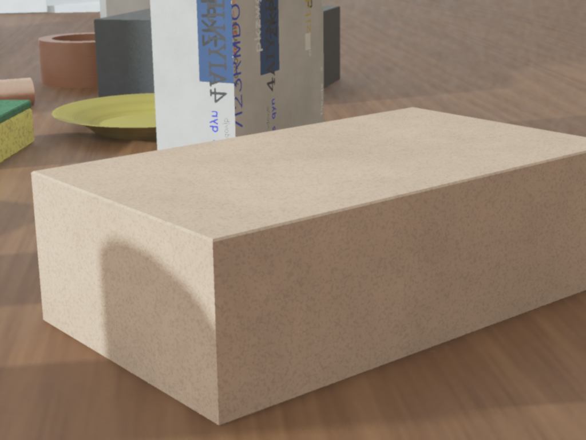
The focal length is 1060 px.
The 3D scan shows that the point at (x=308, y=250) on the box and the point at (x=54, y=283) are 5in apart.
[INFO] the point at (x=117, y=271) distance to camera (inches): 15
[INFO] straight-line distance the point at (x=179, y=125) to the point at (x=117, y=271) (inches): 11
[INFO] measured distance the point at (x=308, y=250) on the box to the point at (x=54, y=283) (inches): 5
